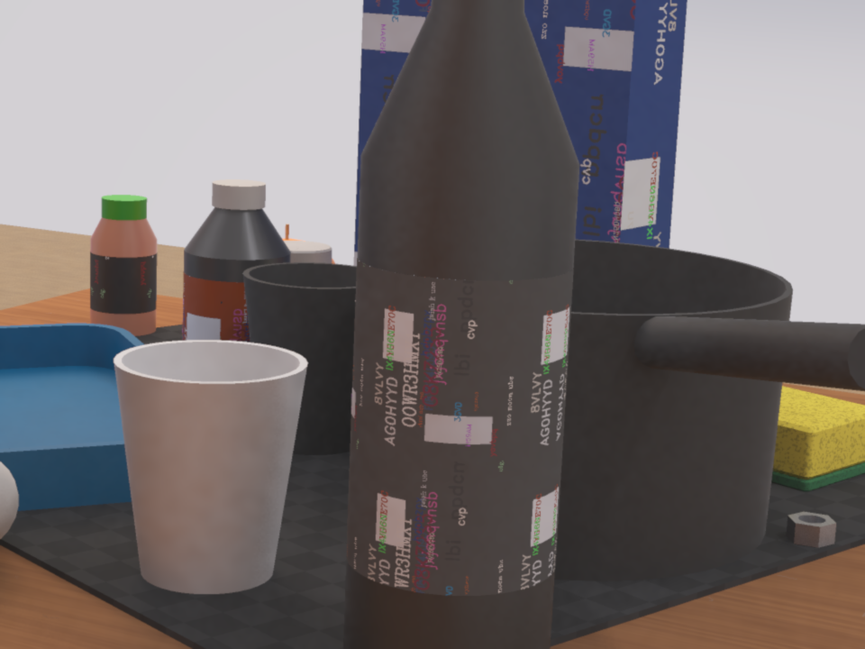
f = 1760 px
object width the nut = 22 millimeters
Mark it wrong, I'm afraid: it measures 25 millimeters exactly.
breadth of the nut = 25 millimeters
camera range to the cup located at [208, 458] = 794 millimeters
